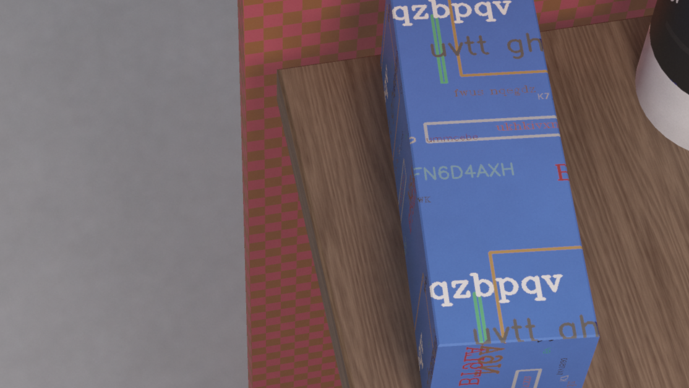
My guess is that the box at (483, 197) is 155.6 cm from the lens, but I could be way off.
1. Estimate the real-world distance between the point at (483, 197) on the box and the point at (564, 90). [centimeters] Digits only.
14.1
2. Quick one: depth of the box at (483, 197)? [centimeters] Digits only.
74.1
